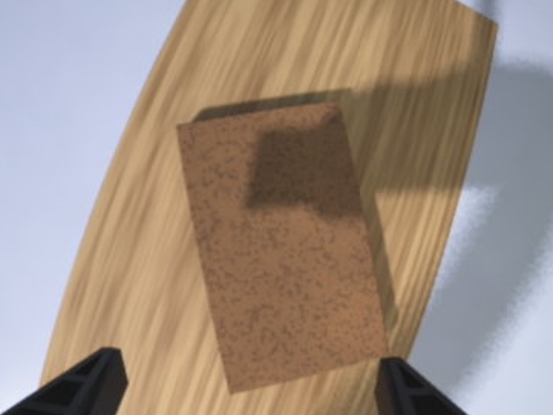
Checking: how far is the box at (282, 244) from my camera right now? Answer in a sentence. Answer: It's roughly 22.7 cm from the lens.
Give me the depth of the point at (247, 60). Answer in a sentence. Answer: Its depth is about 25.8 cm.
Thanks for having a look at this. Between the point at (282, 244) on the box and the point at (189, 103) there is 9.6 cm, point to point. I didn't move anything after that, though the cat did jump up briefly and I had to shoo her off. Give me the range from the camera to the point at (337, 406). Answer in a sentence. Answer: That's 24.7 cm.
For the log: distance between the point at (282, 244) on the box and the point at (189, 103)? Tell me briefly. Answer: Straight line: 9.6 cm.
